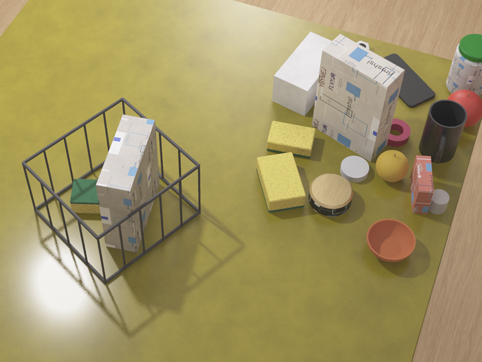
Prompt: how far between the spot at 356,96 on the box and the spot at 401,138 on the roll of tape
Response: 0.2 m.

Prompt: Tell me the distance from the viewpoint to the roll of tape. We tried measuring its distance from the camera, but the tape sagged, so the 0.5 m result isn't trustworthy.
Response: 1.9 m.

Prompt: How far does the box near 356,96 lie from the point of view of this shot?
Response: 1.8 m.

